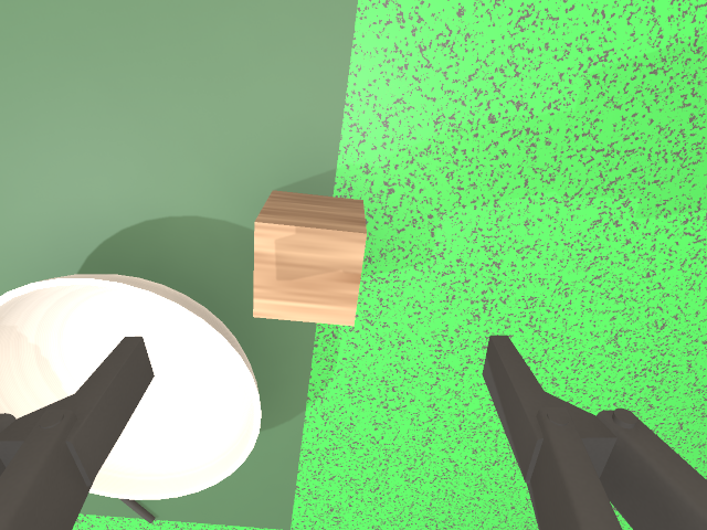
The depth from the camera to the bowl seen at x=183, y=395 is 24.1cm.
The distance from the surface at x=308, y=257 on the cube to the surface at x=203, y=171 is 6.9cm.
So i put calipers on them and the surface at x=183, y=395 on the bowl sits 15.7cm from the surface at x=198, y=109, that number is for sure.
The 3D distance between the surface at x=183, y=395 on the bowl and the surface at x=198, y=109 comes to 15.7cm.
